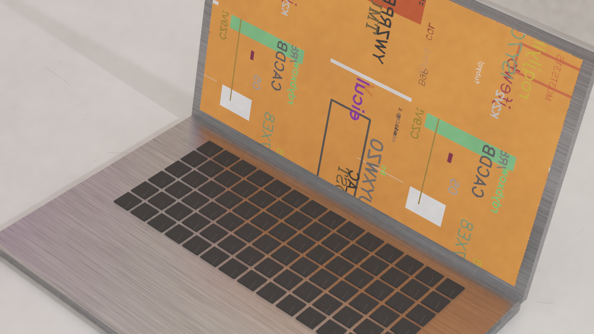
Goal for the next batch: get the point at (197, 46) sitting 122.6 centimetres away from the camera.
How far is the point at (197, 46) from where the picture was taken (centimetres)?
about 118.3 cm
